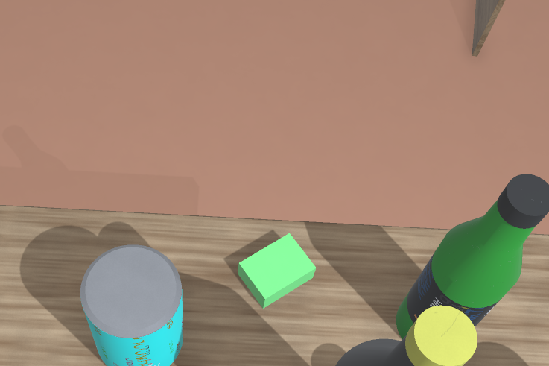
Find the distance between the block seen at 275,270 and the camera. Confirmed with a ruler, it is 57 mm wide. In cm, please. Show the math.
Real size ≈ 5.7 cm (your figure)
Endpoints: (248, 287), (304, 252)
Size in the image = √((304 - 248)² + (287 - 252)²) = 66 px
Focal length ≈ 790 px
Depth = focal length × real size / size in the image = 790 × 5.7 / 66 = 68.2 cm
